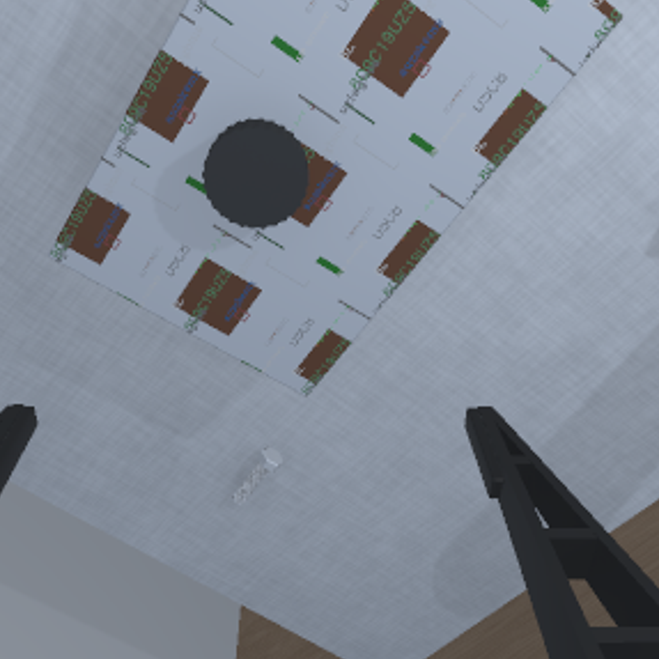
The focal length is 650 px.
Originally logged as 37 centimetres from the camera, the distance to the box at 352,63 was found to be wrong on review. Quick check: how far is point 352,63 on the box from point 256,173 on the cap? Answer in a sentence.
That's roughly 5 centimetres.

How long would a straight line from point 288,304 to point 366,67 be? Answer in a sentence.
It comes to 10 centimetres.

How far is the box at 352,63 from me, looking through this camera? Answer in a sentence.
That's 23 centimetres.

